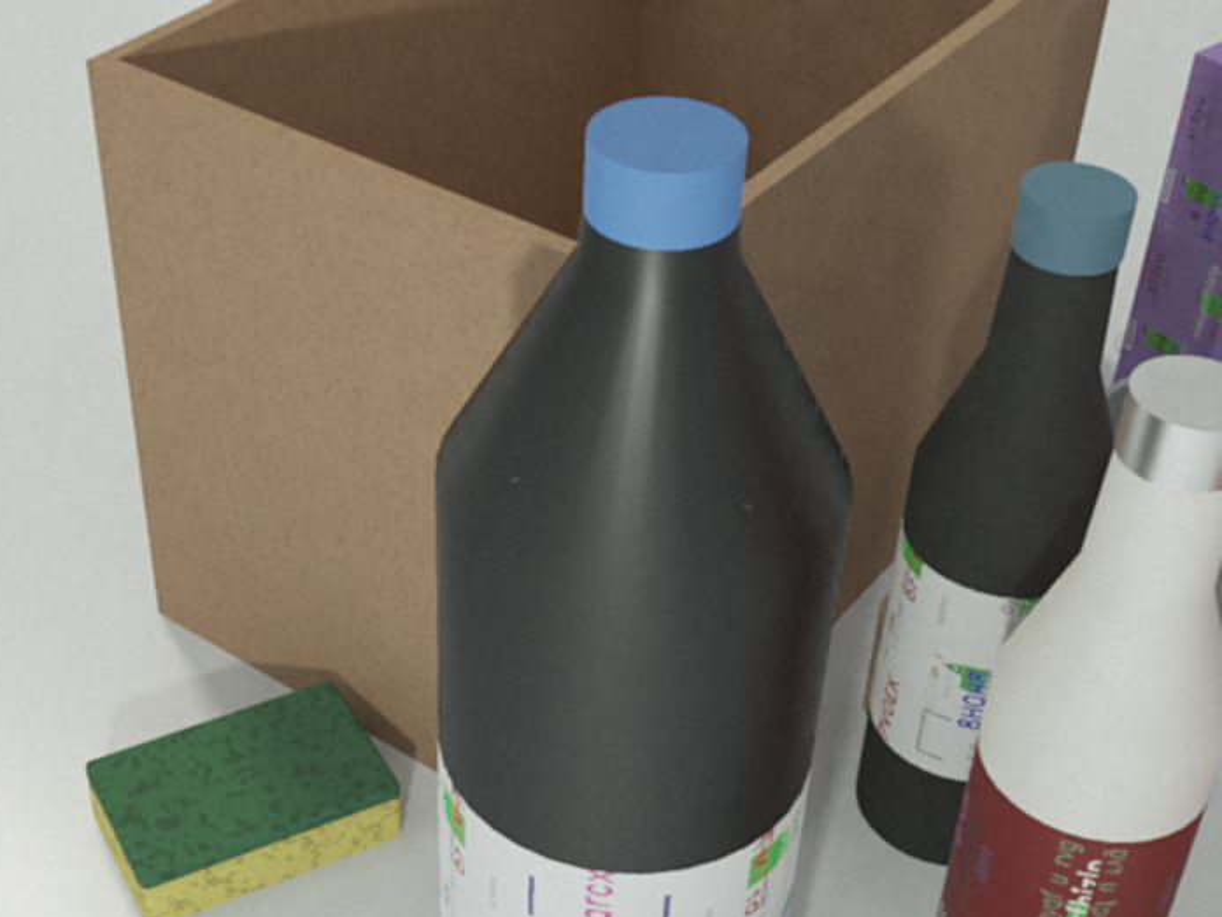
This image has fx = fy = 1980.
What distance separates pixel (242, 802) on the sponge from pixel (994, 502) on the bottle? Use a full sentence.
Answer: The vector from pixel (242, 802) on the sponge to pixel (994, 502) on the bottle has a length of 249 mm.
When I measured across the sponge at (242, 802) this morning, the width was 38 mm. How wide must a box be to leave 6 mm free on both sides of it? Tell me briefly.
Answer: It works out to 50 mm.
